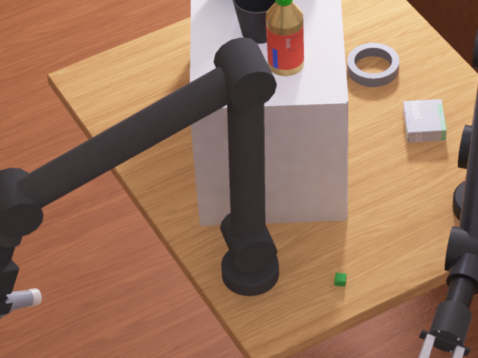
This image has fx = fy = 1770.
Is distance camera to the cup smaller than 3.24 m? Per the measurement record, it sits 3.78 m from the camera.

No.

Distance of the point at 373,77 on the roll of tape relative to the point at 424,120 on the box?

0.19 m.

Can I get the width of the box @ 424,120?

0.09 m.

